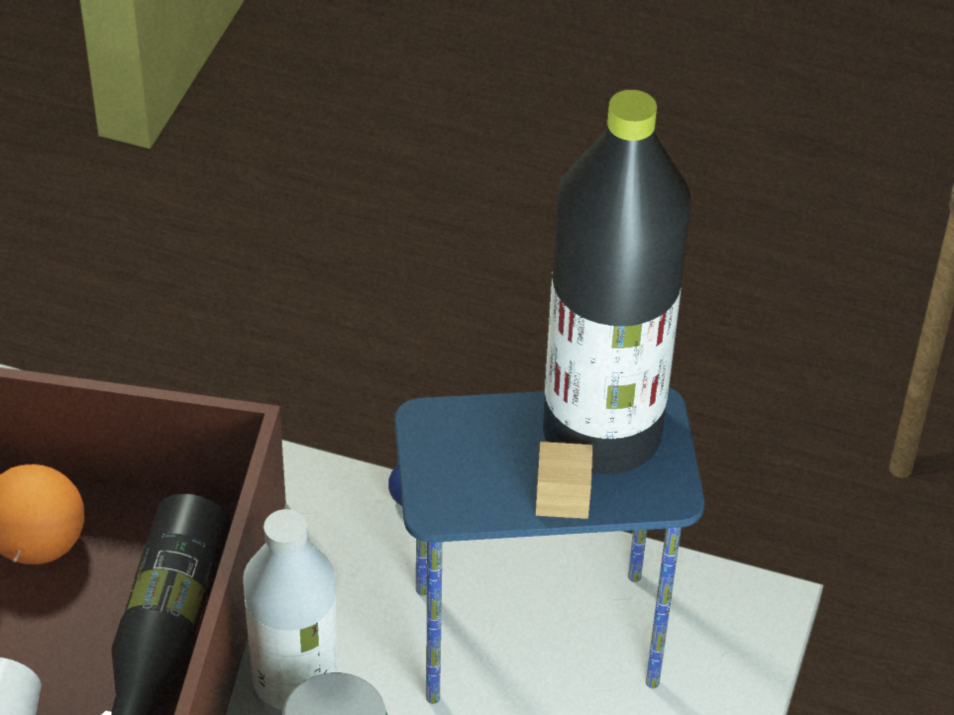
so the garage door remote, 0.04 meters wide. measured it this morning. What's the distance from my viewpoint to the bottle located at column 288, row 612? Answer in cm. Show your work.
True span ≈ 6.4 cm
Edge pixels: (247, 617), (334, 611)
Apparent span = √((334 - 247)² + (617 - 611)²) = 87 px
Focal length ≈ 2340 px
Distance from the camera = focal length · true span / apparent span = 2340 · 6.4 / 87 = 172.1 cm
